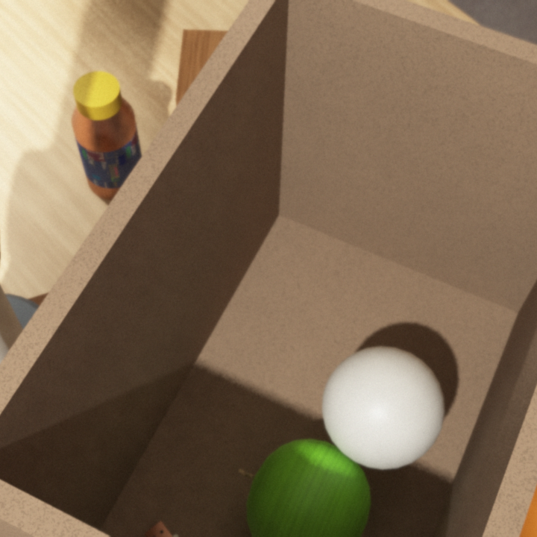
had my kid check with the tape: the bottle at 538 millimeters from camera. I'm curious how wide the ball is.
59 millimeters.
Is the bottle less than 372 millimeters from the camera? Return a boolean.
False
